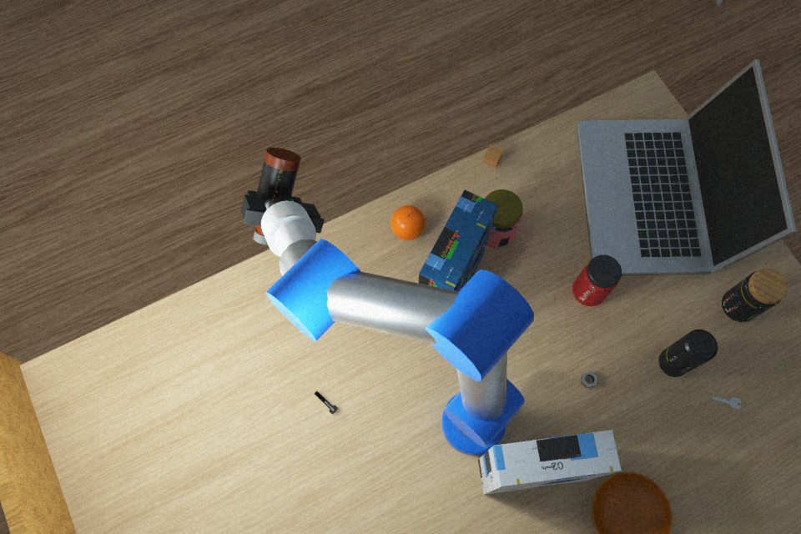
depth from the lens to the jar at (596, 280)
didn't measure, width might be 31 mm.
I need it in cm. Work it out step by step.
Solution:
Real size ≈ 5.9 cm
Edge pixels: (583, 269), (610, 292)
Size in pixels = sqrt((610 - 583)^2 + (292 - 269)^2) = 35 px
Focal length ≈ 720 px
Depth = focal length * real size / size in pixels = 720 * 5.9 / 35 = 121.4 cm
